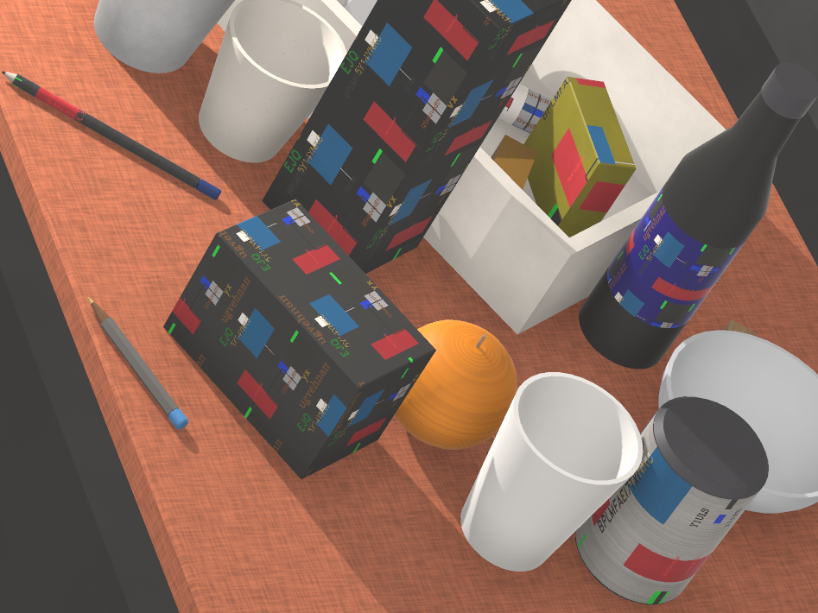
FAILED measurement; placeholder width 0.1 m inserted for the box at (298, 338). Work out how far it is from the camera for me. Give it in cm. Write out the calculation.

Physical span ≈ 10.6 cm
Endpoints: (229, 399), (364, 273)
Span in pixels = √((364 − 229)² + (399 − 273)²) = 185 px
Focal length ≈ 3510 px
Distance = focal length × physical span / span in pixels = 3510 × 10.6 / 185 = 201.1 cm
